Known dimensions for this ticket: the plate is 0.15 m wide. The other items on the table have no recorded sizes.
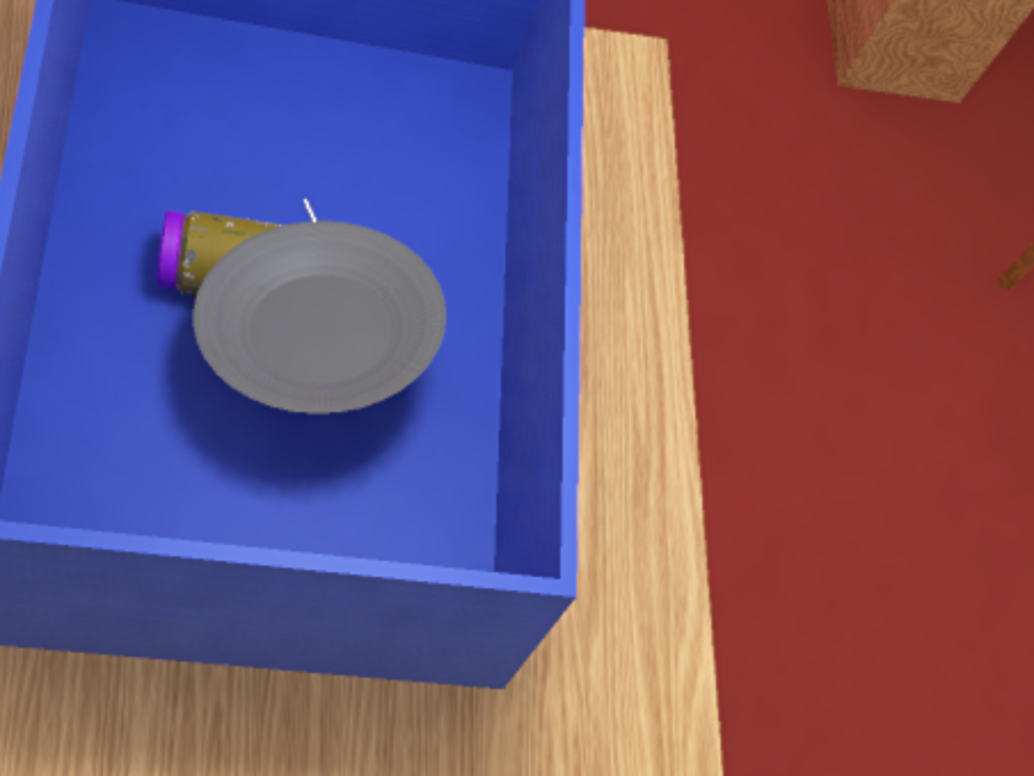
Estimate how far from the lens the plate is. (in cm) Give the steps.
Physical span = 15.0 cm (from the question)
Opposite edges: (195, 318), (444, 318)
Span in pixels = 444 − 195 = 249 px
Focal length ≈ 1620 px
Depth = focal length × physical span ÷ span in pixels = 1620 × 15.0 ÷ 249 = 97.6 cm
